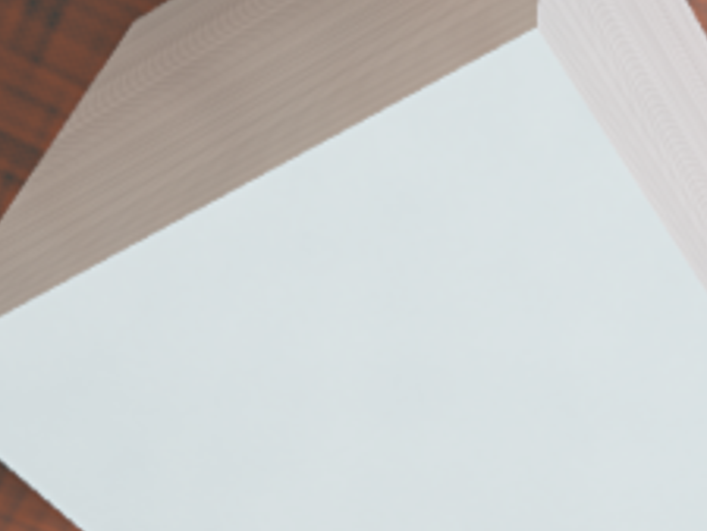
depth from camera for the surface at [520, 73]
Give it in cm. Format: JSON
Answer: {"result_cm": 7.5}
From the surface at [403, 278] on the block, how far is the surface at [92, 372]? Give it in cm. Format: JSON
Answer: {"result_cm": 2.4}
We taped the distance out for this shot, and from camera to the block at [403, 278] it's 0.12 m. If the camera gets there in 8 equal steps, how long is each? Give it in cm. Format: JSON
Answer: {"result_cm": 1.5}
